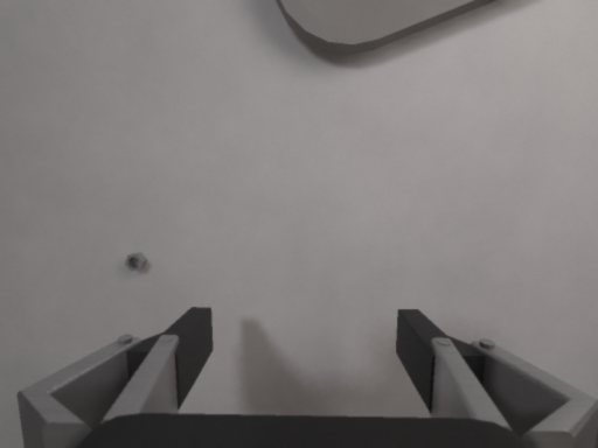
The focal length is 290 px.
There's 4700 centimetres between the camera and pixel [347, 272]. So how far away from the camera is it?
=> About 17.4 centimetres, going by the photo. Is 4700 centimetres a typo?
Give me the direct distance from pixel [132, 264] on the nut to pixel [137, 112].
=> Approximately 8.8 centimetres
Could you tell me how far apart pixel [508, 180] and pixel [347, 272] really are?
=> Approximately 10.4 centimetres
